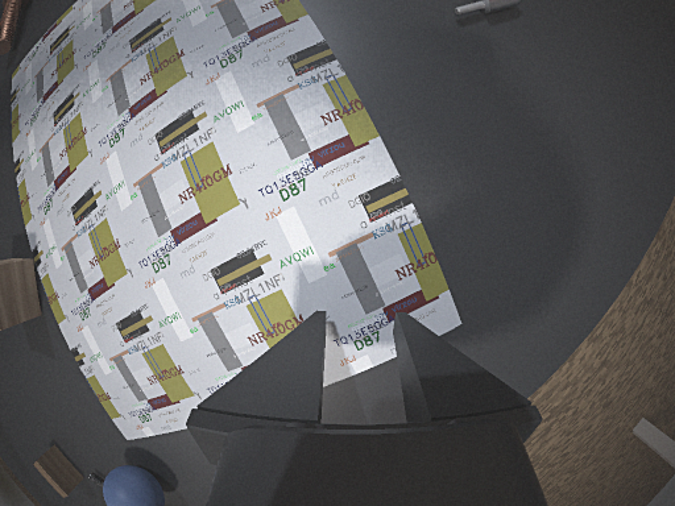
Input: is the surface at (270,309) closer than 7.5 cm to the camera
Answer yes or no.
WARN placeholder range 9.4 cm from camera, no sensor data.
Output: no
